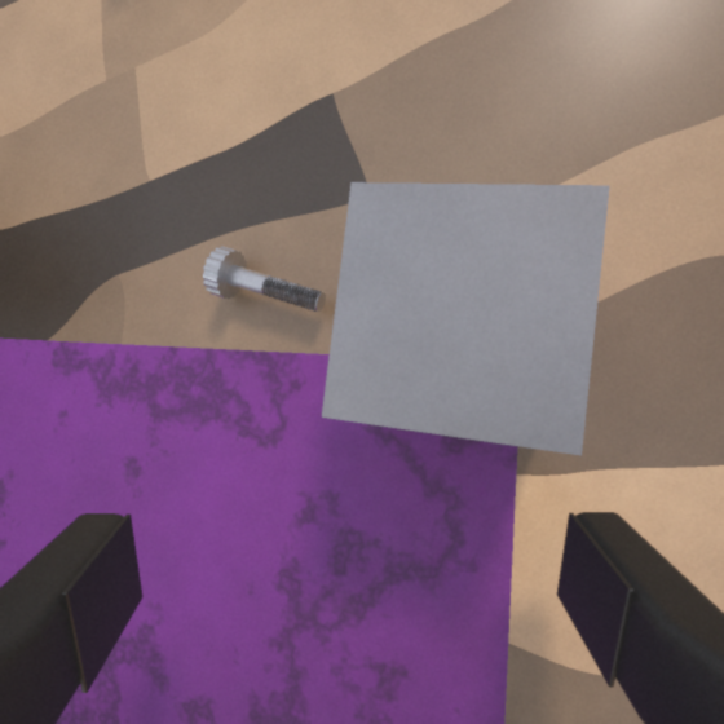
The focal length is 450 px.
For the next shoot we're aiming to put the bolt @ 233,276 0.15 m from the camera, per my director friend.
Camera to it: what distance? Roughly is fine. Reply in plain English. 0.13 m or so.
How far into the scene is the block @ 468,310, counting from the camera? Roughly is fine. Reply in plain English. Maybe 0.08 m.
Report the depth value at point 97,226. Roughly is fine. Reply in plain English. About 0.15 m.
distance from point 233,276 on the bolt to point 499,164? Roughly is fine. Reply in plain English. They're about 0.08 m apart.
